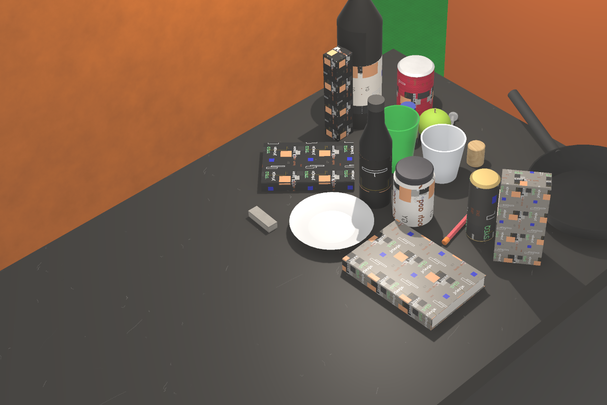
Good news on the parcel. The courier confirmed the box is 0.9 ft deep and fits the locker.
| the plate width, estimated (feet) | 0.5 |
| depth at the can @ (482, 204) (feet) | 6.5 |
